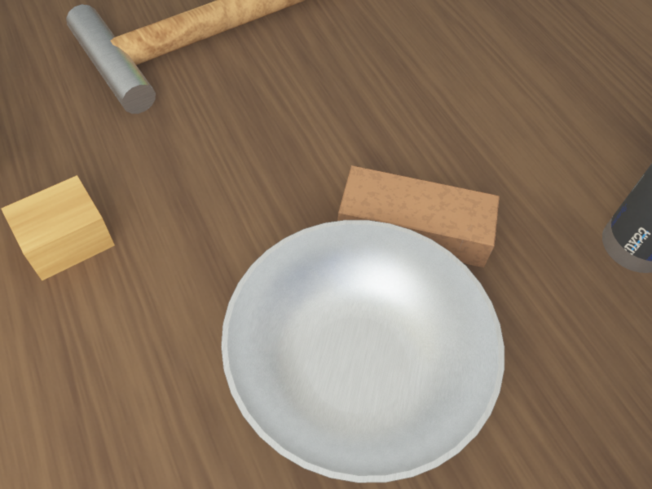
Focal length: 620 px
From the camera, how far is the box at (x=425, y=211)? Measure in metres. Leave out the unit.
0.406
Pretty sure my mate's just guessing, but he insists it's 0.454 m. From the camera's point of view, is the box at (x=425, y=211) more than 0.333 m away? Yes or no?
Yes
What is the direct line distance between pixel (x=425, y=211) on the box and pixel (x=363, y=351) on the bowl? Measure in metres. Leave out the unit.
0.101
